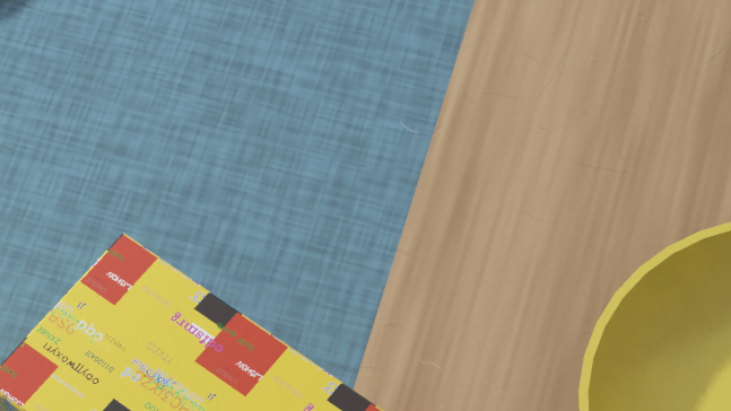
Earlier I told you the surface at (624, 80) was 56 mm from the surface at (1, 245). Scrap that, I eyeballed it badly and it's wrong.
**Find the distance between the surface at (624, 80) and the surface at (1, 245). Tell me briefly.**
About 228 mm, straight-line.

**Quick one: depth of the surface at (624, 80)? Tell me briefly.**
About 874 mm.

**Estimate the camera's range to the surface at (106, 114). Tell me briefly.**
That's 863 mm.

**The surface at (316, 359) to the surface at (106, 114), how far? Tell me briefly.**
Close to 122 mm.

